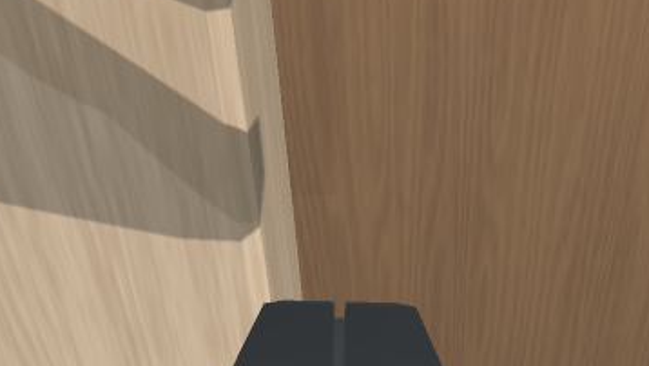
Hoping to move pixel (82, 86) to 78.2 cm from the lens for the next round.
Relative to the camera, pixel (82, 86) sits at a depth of 9.8 cm.
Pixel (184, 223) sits 11 cm from the camera.
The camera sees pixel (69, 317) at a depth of 12.2 cm.
